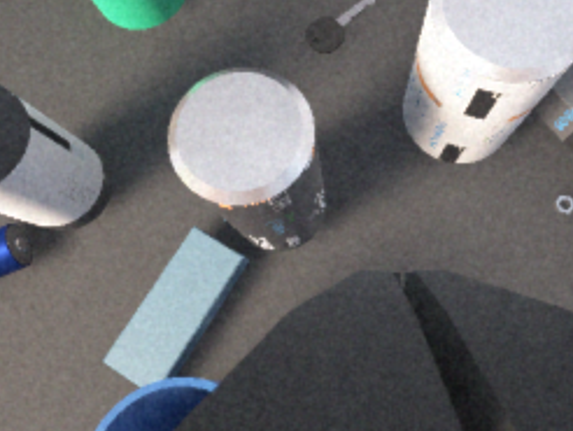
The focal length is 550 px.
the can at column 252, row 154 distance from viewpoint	0.192 meters
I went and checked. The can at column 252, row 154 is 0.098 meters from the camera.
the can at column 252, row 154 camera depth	0.098 meters
